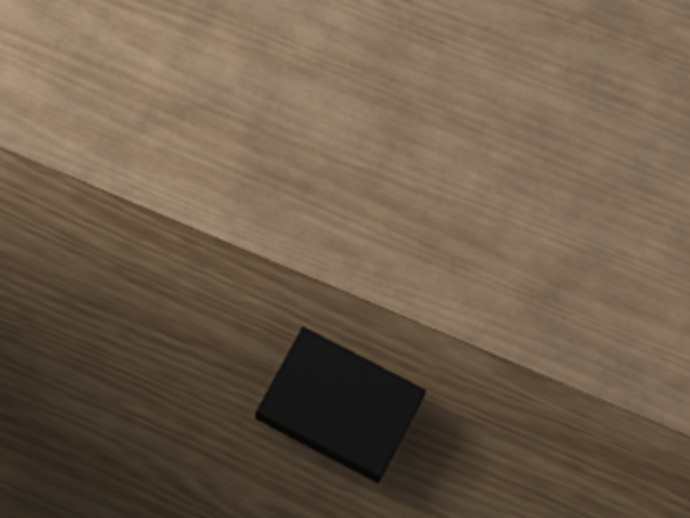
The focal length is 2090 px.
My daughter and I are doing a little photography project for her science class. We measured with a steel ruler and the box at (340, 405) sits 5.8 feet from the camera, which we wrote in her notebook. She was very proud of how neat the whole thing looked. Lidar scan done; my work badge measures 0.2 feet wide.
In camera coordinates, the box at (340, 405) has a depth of 5.8 feet.
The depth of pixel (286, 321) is 6 feet.
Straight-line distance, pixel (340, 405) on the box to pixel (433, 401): 0.3 feet.
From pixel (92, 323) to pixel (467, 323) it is 3.1 feet.
